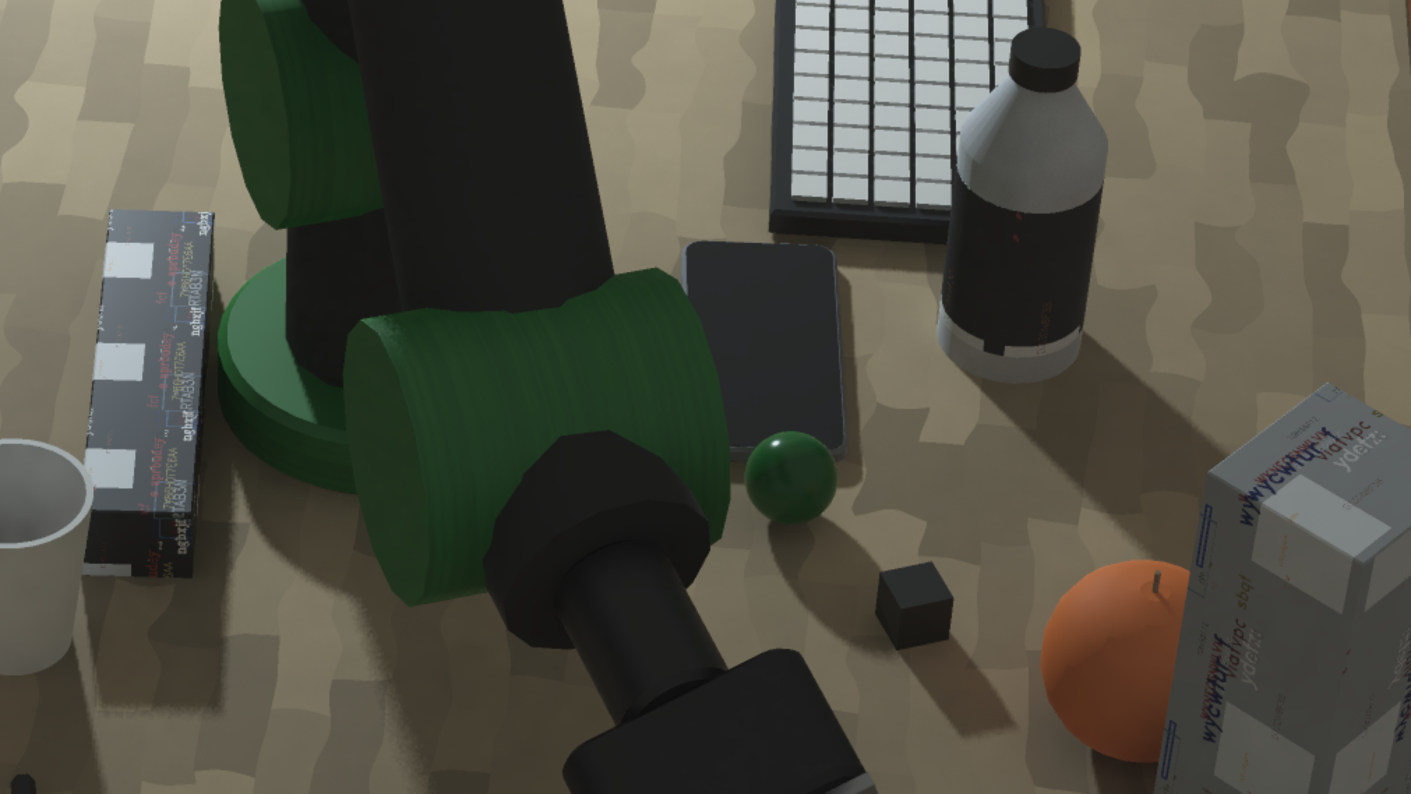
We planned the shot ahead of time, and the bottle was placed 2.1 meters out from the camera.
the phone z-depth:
2.16 meters
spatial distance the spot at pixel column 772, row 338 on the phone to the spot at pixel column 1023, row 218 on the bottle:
0.13 meters
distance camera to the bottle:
2.1 meters
